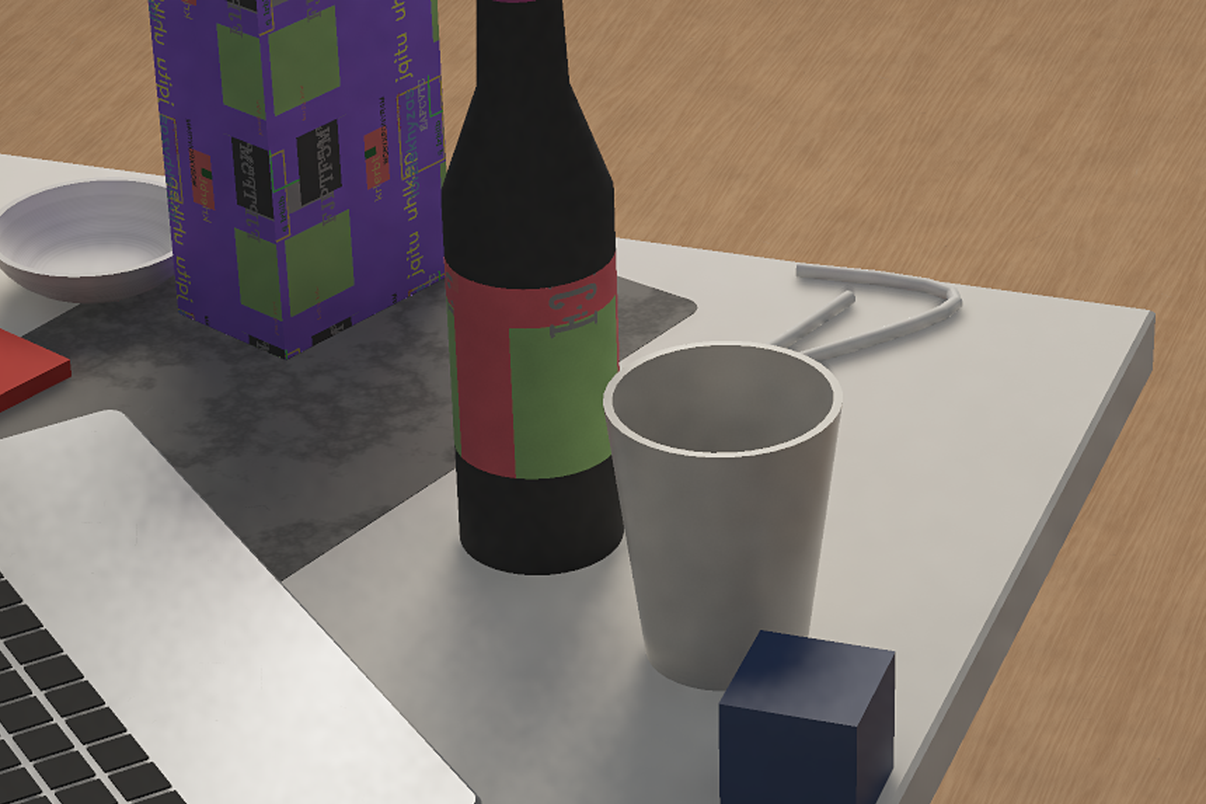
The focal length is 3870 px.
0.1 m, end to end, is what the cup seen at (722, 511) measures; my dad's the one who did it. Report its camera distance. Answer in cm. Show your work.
True span = 10.0 cm (as stated)
Edge pixels: (712, 341), (762, 628)
Span in pixels = √((762 - 712)² + (628 - 341)²) = 291 px
Depth = focal length × true span / span in pixels = 3870 × 10.0 / 291 = 133.0 cm
